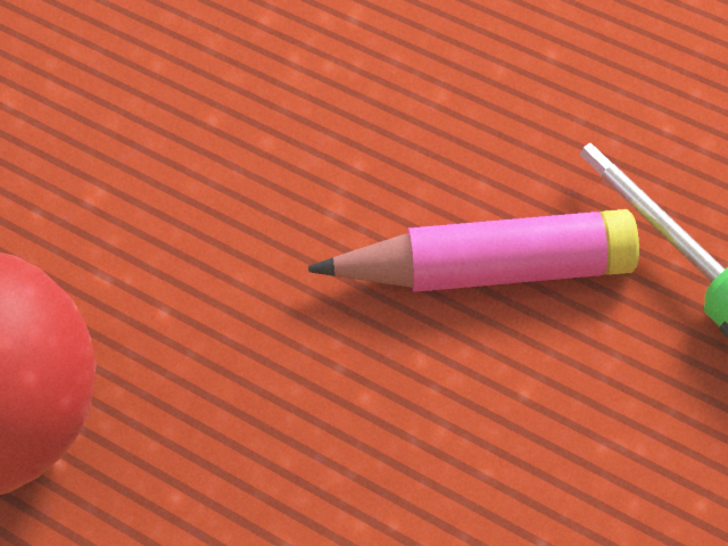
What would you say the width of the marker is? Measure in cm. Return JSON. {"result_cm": 1.7}
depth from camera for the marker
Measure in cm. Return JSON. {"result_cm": 39}
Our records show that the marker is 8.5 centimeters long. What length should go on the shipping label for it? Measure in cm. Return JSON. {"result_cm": 8.5}
